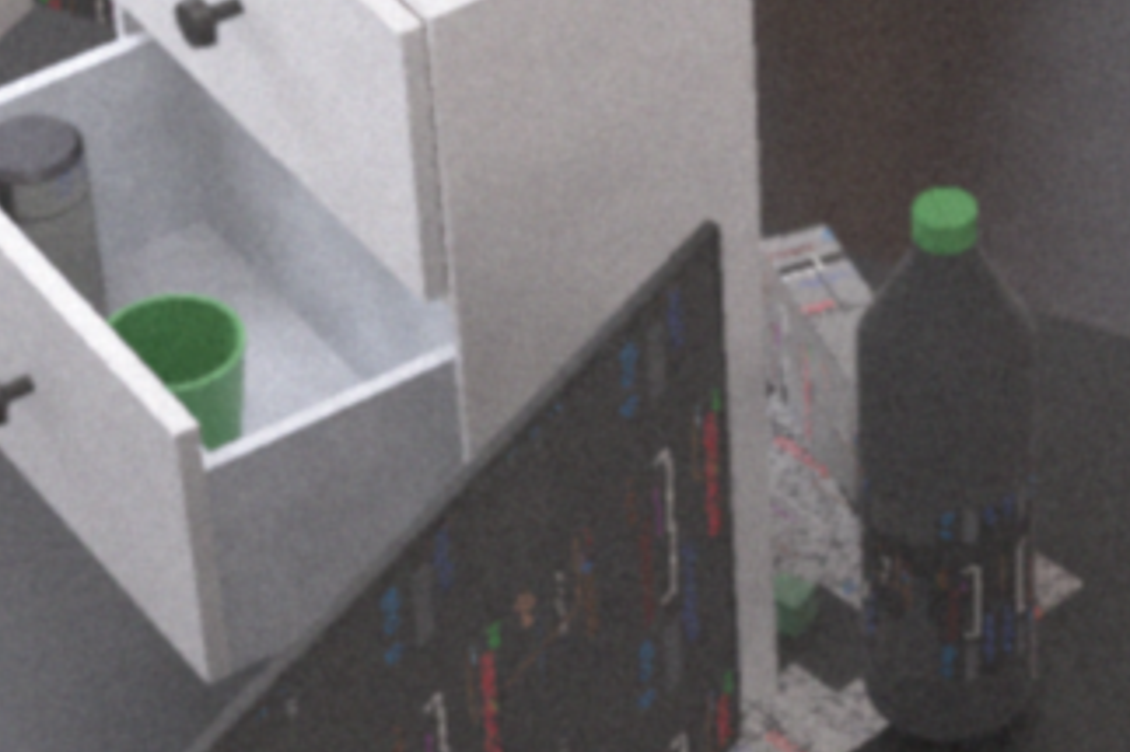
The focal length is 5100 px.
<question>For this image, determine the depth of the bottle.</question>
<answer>2.47 m</answer>
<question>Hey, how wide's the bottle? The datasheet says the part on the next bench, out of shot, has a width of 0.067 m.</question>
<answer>0.09 m</answer>
